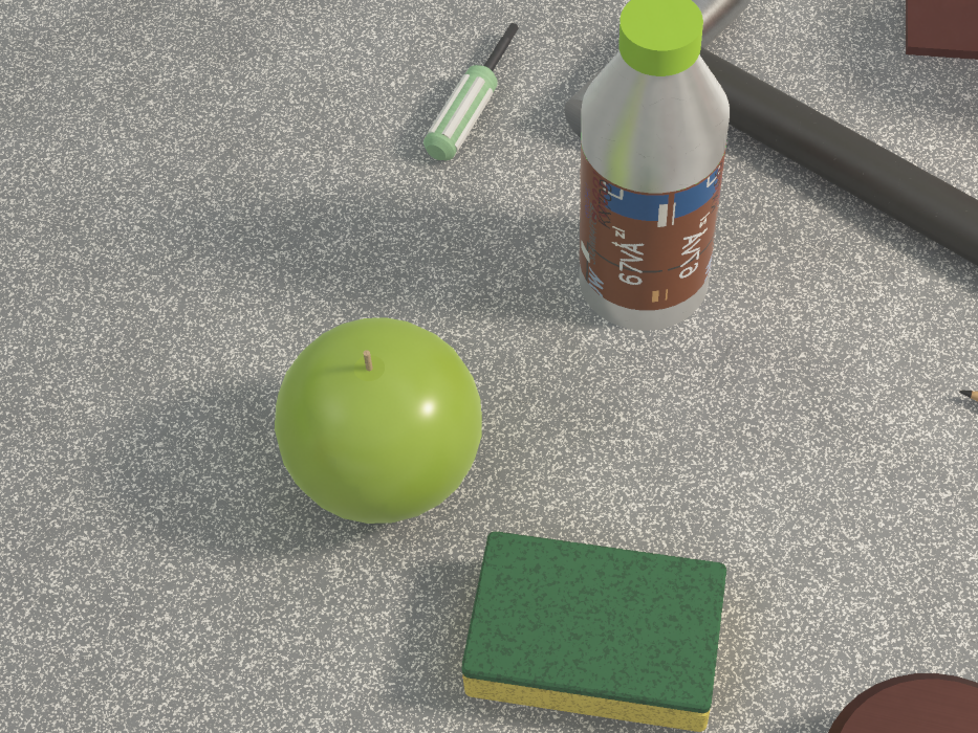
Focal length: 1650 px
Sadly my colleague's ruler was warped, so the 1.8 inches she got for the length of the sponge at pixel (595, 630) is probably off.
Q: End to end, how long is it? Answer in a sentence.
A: My estimate is 3.6 inches.
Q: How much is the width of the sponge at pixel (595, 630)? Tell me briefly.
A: About 2.5 inches across.
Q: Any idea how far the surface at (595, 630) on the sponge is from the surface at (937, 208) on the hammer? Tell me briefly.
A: Close to 9.8 inches.
